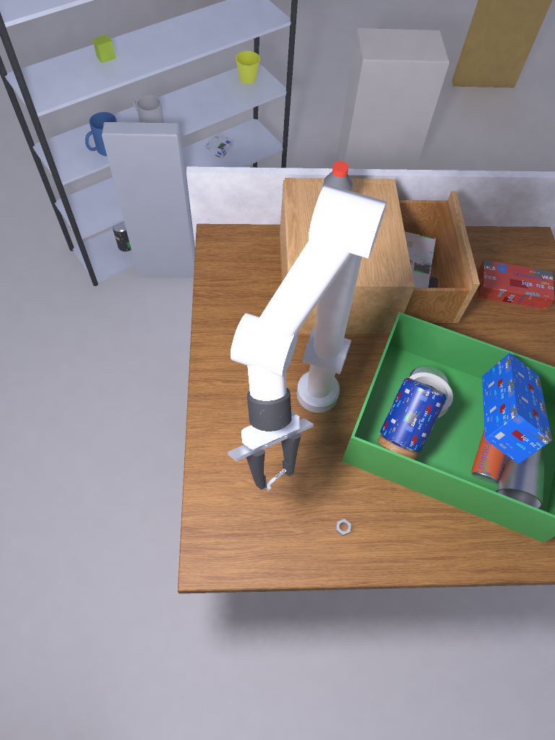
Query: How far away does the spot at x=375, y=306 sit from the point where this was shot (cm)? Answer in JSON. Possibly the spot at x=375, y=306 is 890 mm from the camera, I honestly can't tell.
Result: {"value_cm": 121}
